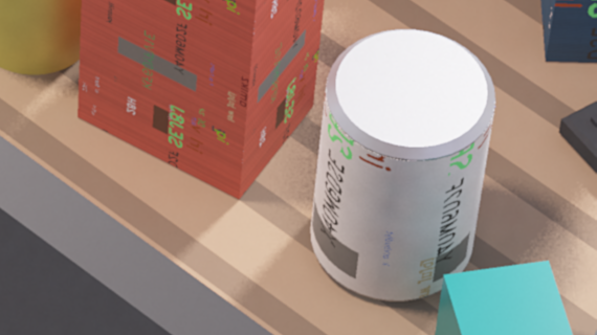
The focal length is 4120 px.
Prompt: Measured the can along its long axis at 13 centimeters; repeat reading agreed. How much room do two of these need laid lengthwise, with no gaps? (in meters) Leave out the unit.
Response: 0.26

